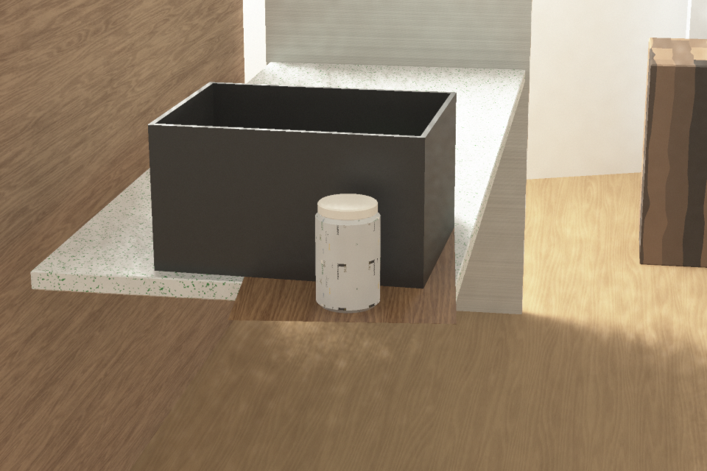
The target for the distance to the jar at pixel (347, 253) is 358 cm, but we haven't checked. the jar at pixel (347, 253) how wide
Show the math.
Distance from the camera ≈ 207.1 cm
Opposite edges: (315, 253), (379, 253)
Size in pixels = 379 − 315 = 64 px
Focal length ≈ 1540 px
Physical size = distance from the camera × size in pixels / focal length = 207.1 × 64 / 1540 = 8.6 cm
